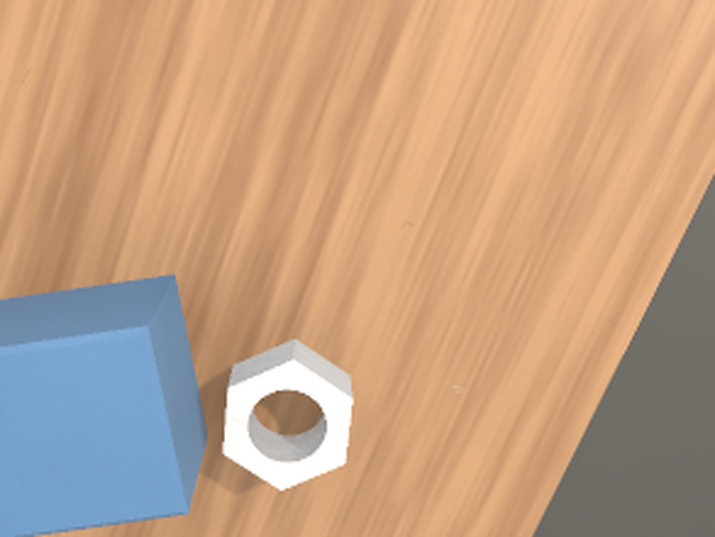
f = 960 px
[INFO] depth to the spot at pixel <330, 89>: 0.243 metres.
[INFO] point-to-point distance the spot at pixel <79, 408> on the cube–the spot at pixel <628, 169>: 0.149 metres.
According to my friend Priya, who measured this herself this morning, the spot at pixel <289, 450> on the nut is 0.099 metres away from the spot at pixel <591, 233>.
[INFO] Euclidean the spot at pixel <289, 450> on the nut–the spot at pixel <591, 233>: 0.099 metres.
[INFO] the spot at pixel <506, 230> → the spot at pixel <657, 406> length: 0.068 metres.
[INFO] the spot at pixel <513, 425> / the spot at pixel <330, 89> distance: 0.105 metres.
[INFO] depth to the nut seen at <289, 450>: 0.256 metres.
